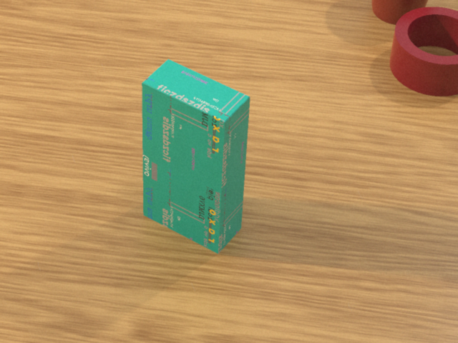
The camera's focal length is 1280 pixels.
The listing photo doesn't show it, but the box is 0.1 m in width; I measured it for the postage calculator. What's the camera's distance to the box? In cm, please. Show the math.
Actual size = 10.0 cm (your figure)
Edges: (142, 153), (245, 160)
Size in pixels = sqrt((245 - 142)^2 + (160 - 153)^2) = 103 px
Depth = focal length * actual size / size in pixels = 1280 * 10.0 / 103 = 124.3 cm
